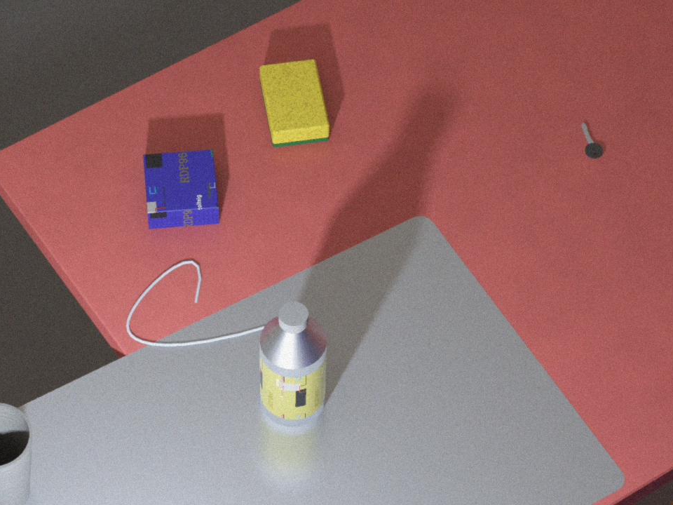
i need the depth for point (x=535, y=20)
9.9 ft
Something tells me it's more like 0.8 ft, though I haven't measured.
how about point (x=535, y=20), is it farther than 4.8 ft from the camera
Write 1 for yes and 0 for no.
1
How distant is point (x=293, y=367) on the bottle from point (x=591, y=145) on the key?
1.7 ft
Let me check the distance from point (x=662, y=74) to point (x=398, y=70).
1 ft
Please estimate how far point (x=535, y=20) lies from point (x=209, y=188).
1.5 ft
